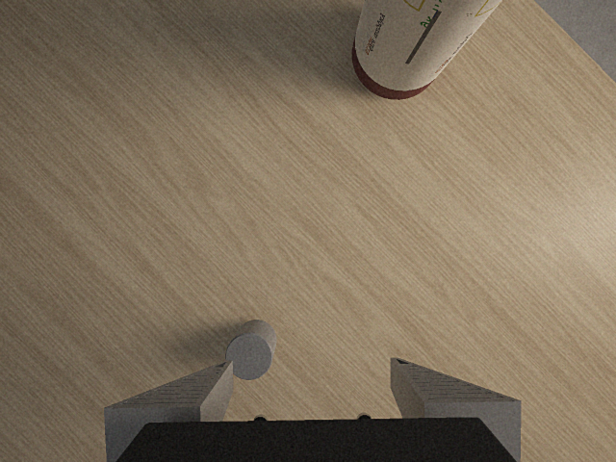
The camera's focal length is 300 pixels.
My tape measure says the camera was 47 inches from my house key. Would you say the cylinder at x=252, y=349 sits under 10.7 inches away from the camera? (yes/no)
Yes
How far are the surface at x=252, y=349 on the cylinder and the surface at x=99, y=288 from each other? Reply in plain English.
I'd say 5.1 inches.
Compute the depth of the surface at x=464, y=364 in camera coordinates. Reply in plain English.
It's roughly 9.1 inches from the lens.
